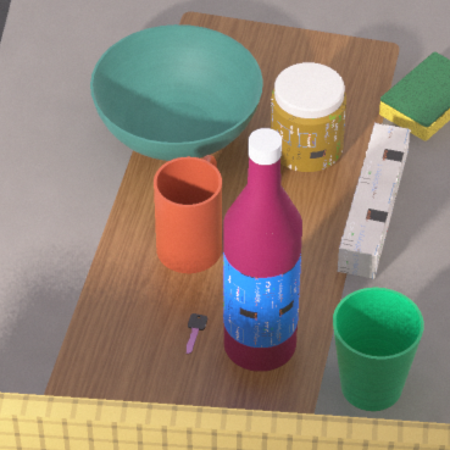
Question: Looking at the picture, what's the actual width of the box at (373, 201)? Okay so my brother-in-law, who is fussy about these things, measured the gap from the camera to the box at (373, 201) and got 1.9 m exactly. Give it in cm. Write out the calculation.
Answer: Distance from the camera ≈ 190.0 cm, as given
Endpoints: (354, 195), (393, 205)
Apparent size = √((393 - 354)² + (205 - 195)²) = 40 px
Focal length ≈ 1760 px
Actual size = distance from the camera · apparent size / focal length = 190.0 · 40 / 1760 = 4.3 cm
